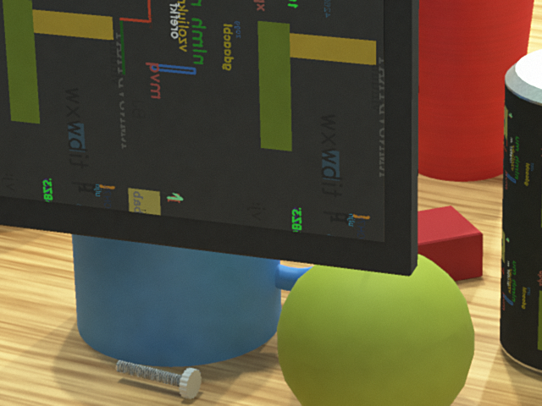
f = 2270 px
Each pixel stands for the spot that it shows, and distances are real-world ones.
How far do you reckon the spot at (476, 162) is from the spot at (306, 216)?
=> approx. 35.5 centimeters
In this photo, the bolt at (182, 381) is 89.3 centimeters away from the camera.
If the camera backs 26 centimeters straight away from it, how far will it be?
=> 115.3 centimeters
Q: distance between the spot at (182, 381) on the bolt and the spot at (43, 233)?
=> approx. 18 centimeters
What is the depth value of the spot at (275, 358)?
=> approx. 92.9 centimeters
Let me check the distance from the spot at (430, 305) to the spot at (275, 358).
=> approx. 11.1 centimeters
